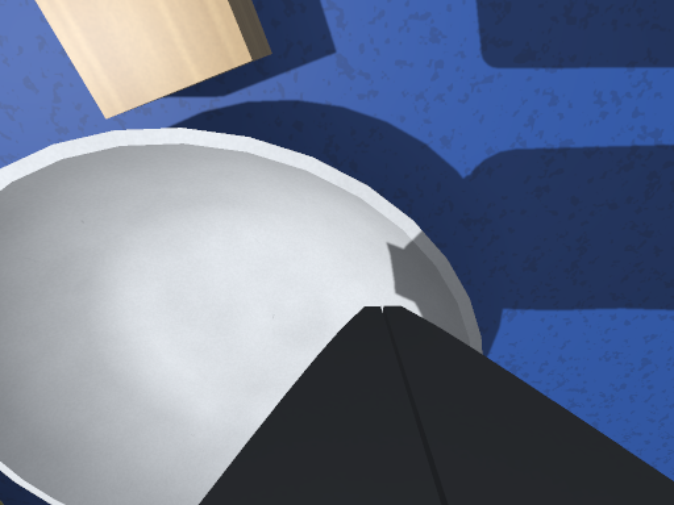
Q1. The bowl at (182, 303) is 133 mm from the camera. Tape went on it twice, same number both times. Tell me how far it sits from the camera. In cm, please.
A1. 13.3 cm

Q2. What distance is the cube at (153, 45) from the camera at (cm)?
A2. 7.4 cm

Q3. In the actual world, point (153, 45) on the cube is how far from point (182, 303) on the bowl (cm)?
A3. 8.1 cm

